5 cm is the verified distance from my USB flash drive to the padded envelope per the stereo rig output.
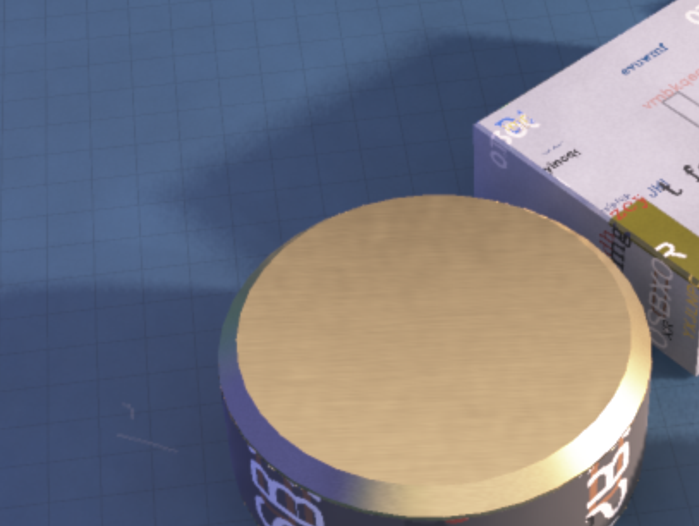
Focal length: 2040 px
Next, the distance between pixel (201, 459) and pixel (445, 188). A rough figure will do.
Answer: Approximately 10 cm.
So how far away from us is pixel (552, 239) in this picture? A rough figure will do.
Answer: Approximately 41 cm.
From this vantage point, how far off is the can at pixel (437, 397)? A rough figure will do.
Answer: Approximately 38 cm.
